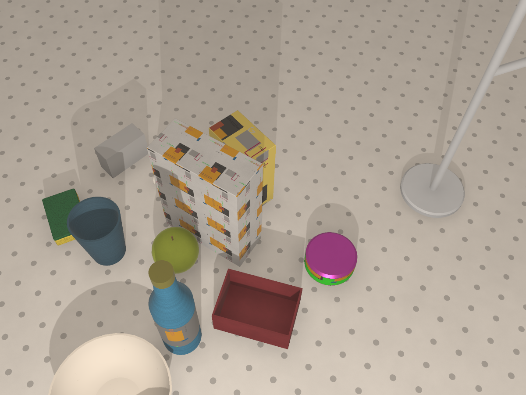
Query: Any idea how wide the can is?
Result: 8.2 cm
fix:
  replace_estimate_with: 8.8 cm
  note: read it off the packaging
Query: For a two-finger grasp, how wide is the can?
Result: 8.8 cm
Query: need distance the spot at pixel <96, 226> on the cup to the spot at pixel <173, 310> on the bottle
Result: 29.8 cm
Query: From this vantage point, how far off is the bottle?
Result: 74.7 cm
